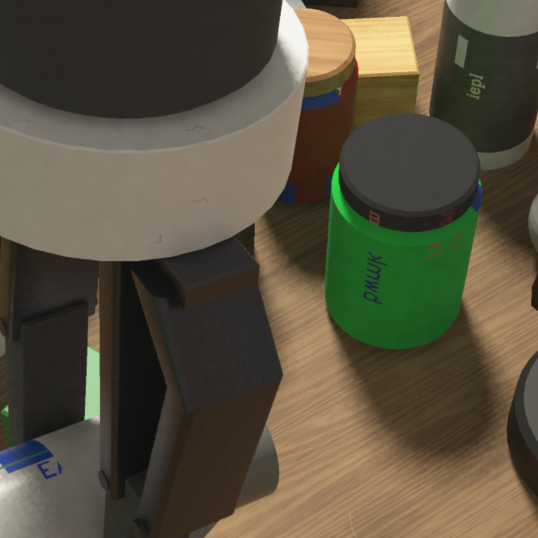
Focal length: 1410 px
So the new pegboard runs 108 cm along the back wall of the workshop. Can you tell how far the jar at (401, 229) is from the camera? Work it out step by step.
Real size ≈ 7.3 cm
Opposite edges: (329, 216), (472, 245)
Size in pixels = √((472 - 329)² + (245 - 216)²) = 146 px
Distance from the camera = focal length · real size / size in pixels = 1410 · 7.3 / 146 = 70.5 cm
